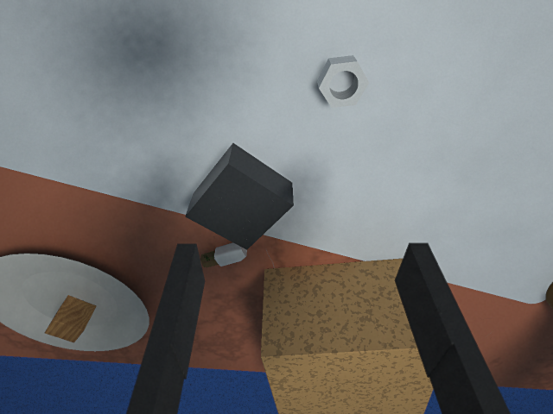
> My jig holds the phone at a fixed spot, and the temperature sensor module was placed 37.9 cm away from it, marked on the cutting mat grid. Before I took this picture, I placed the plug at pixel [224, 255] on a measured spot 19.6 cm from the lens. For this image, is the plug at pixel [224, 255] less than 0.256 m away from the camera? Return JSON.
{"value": true}
